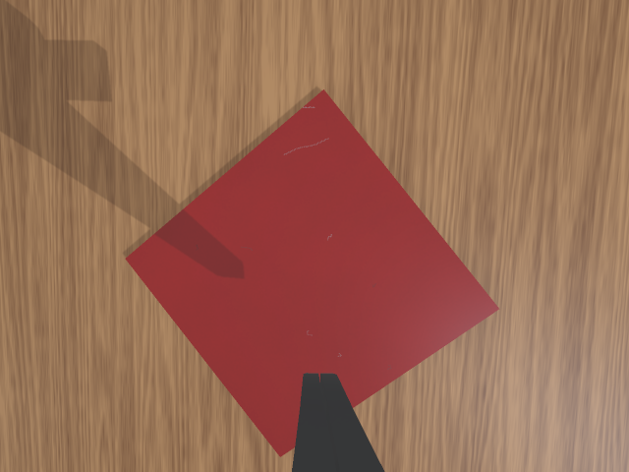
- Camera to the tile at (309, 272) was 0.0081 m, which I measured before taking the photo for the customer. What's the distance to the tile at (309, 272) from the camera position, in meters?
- About 0.128 m, going by the photo. Is 0.0081 m a typo?
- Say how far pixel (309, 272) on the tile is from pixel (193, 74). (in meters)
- 0.089 m
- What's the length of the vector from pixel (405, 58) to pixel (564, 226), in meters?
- 0.082 m
